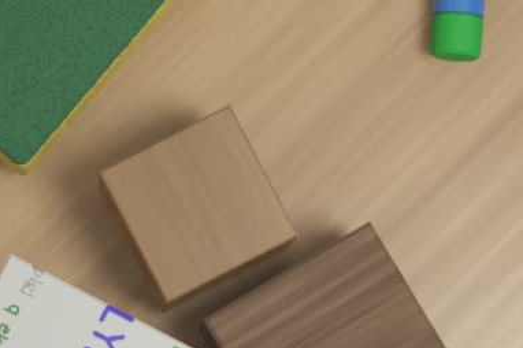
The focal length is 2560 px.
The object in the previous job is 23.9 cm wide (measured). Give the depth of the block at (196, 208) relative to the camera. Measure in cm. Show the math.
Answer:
Actual size ≈ 4.6 cm
Edge pixels: (128, 244), (264, 173)
Size in pixels = sqrt((264 - 128)^2 + (244 - 173)^2) = 153 px
Depth = focal length * actual size / size in pixels = 2560 * 4.6 / 153 = 77.0 cm
